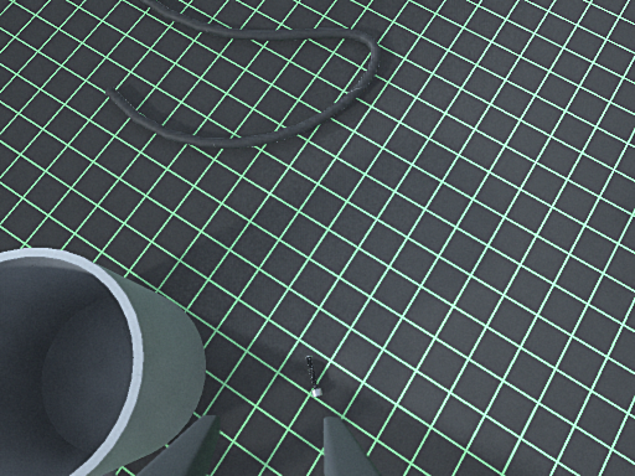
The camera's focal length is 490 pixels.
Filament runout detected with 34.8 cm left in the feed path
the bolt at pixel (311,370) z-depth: 22.4 cm
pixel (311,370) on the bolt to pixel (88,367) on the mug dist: 10.4 cm
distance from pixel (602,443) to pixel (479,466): 5.6 cm
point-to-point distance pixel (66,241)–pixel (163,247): 5 cm
